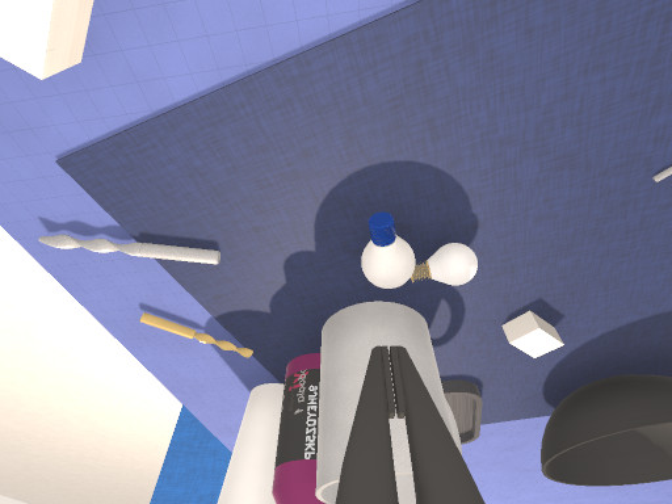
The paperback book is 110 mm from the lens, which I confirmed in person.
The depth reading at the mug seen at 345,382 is 213 mm.
